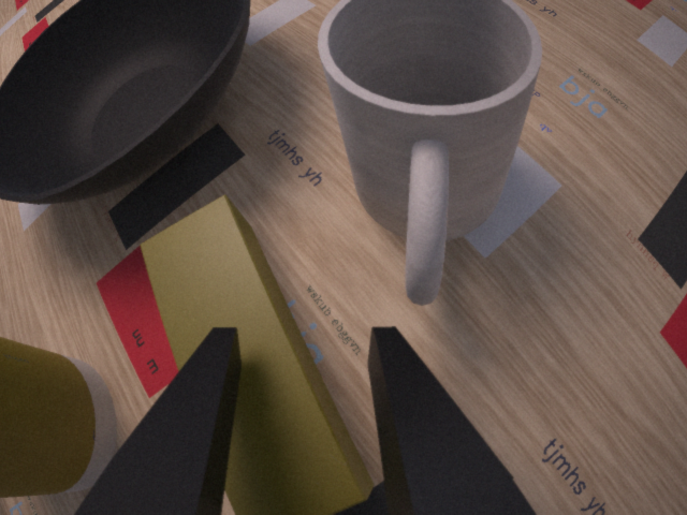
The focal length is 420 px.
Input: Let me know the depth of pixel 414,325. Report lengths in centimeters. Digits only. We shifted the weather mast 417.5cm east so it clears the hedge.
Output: 15.8
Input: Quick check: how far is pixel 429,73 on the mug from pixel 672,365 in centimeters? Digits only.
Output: 15.7
